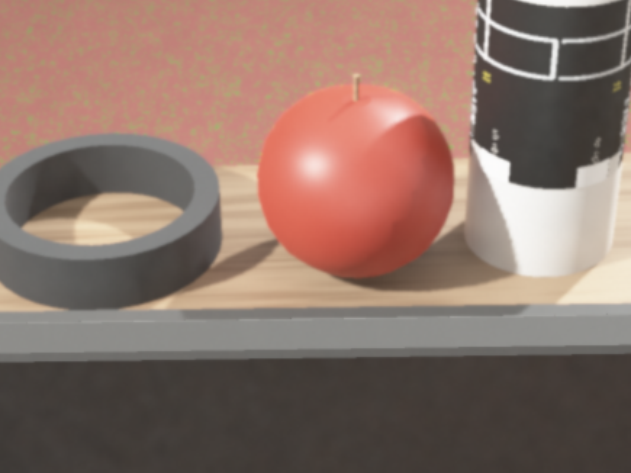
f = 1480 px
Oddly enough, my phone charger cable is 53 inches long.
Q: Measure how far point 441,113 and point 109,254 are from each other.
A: 65.3 inches
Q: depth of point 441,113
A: 86.1 inches
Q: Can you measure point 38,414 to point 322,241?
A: 12.2 inches
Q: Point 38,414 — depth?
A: 9.7 inches
